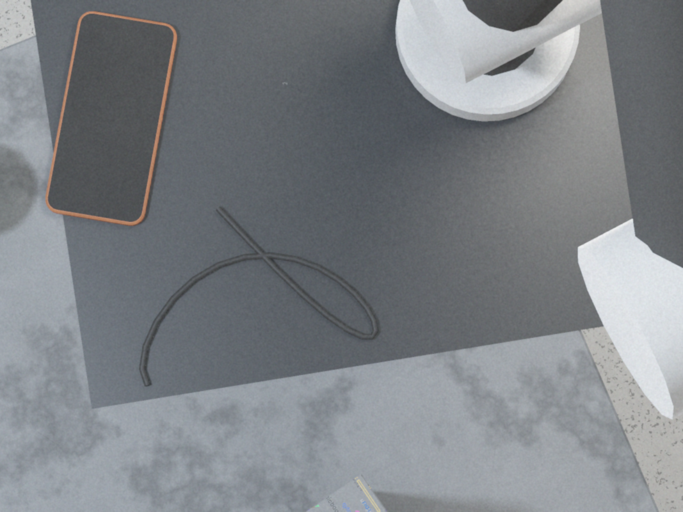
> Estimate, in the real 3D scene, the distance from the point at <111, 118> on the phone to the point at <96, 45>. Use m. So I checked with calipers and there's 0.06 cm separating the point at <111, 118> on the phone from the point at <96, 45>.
I think there's been a mix-up: it looks like 0.06 m, not 0.06 cm.
